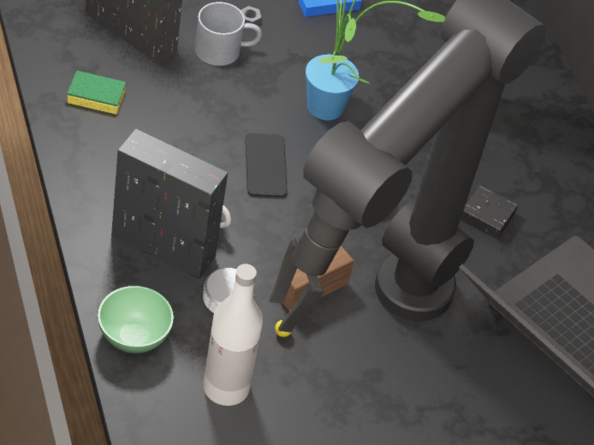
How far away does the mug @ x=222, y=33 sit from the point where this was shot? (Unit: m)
3.18m
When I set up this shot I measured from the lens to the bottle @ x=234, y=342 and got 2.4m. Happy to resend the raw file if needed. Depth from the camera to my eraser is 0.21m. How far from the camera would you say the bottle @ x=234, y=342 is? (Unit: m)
2.4m
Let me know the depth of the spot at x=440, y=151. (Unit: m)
2.43m
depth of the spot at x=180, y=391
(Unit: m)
2.53m
